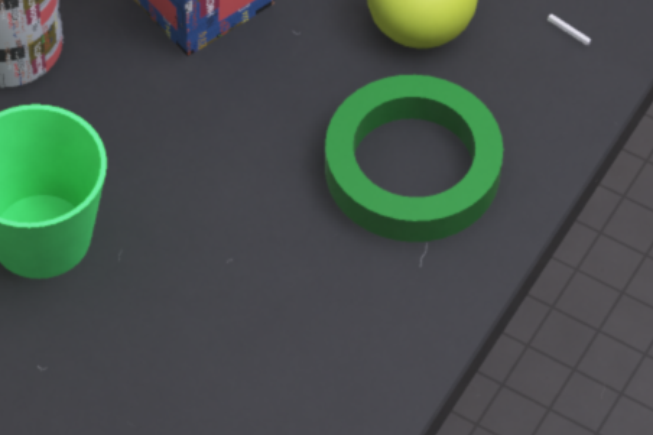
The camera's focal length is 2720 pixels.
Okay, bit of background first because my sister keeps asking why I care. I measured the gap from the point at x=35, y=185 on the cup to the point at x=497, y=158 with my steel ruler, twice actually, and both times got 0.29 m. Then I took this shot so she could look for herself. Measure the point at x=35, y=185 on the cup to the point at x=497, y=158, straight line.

0.29 m

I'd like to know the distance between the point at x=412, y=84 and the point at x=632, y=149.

1.07 m

